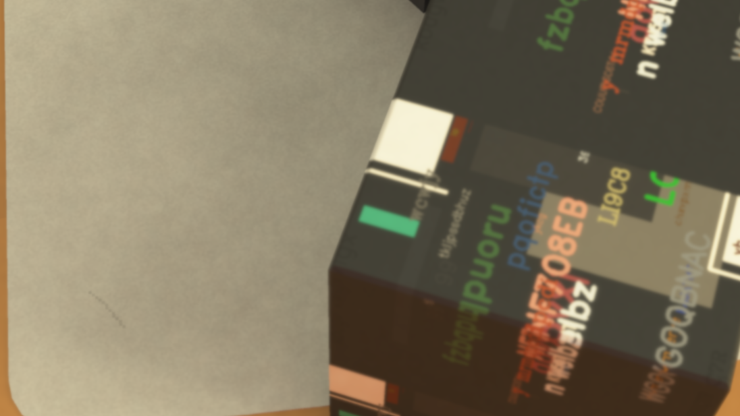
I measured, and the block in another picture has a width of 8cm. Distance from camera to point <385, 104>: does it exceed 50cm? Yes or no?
no
